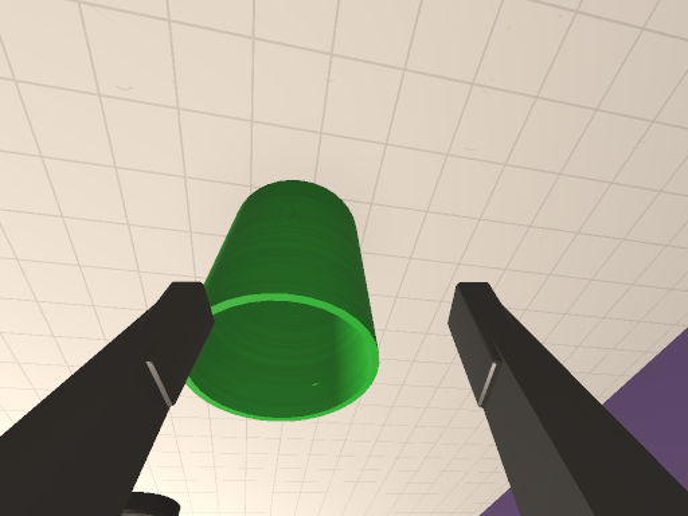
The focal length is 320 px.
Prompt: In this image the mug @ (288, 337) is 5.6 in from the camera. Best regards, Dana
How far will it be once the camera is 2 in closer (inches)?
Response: 3.6 in.

